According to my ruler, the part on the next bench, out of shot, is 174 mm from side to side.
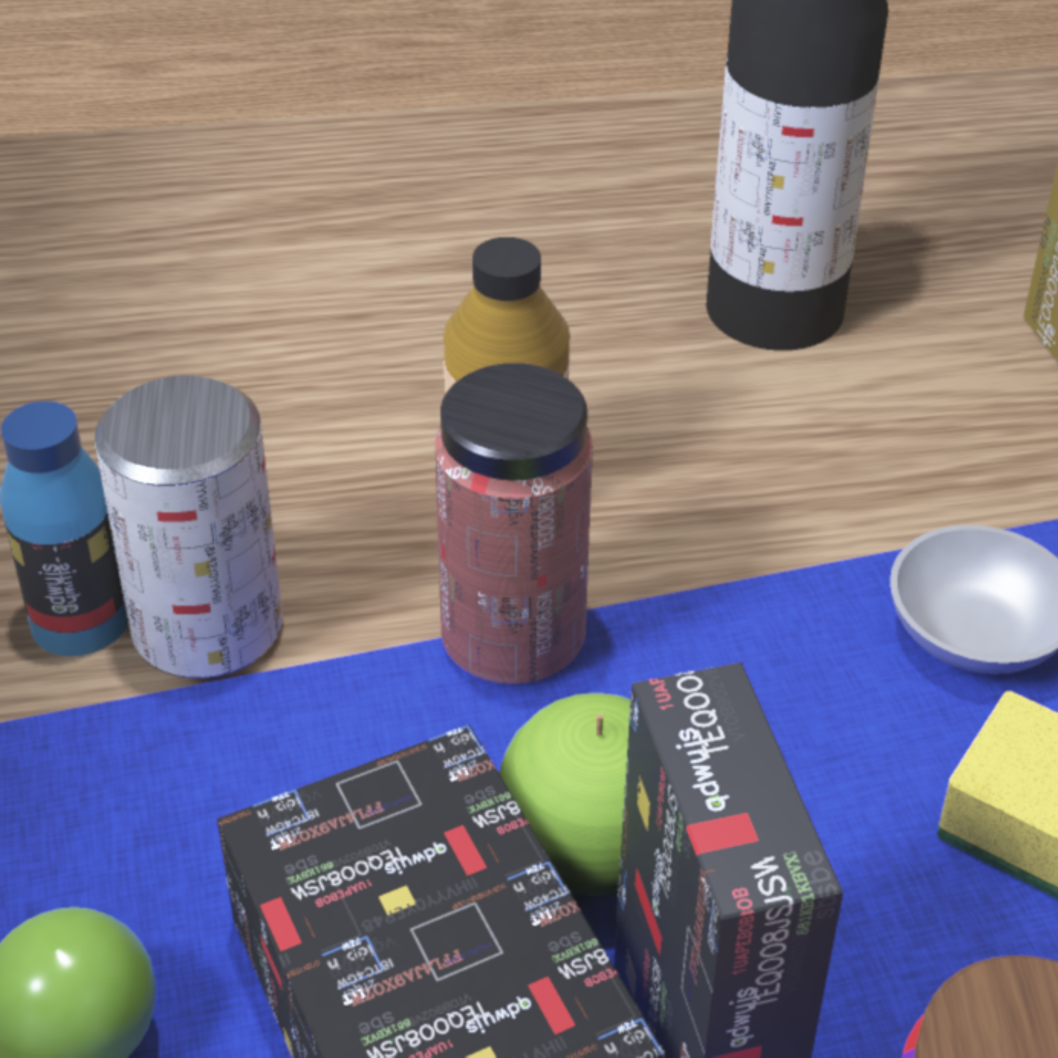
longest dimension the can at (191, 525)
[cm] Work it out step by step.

Distance ~ 79.3 cm
Opposite edges: (171, 376), (206, 677)
Size in the image = sqrt((206 - 171)**2 + (677 - 376)**2) = 303 px
Focal length ~ 1890 px
Real size = distance * size in the image / focal length = 79.3 * 303 / 1890 = 12.7 cm
